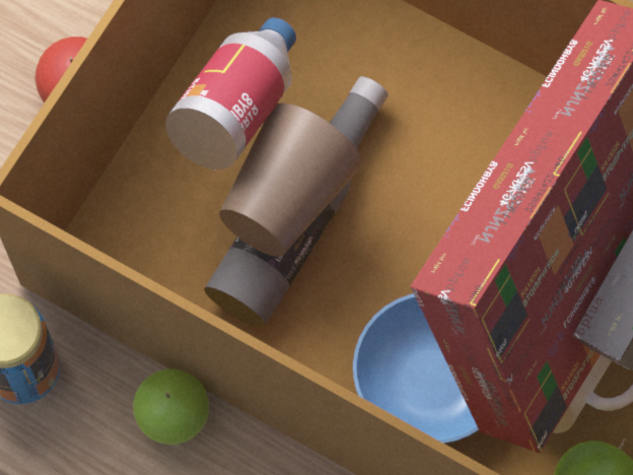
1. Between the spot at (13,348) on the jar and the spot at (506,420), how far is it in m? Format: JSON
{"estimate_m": 0.4}
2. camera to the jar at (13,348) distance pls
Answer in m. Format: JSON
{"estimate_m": 2.3}
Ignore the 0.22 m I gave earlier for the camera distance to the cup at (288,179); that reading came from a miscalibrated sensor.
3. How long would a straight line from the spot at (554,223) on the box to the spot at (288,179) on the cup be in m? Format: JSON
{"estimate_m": 0.25}
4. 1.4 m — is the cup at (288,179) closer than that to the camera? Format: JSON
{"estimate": false}
